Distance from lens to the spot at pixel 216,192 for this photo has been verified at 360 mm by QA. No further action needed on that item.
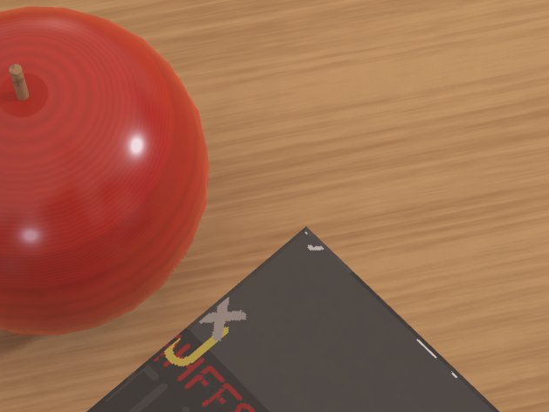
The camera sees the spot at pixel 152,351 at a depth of 345 mm.
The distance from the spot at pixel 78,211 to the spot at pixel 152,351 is 50 mm.
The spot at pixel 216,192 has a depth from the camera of 360 mm.
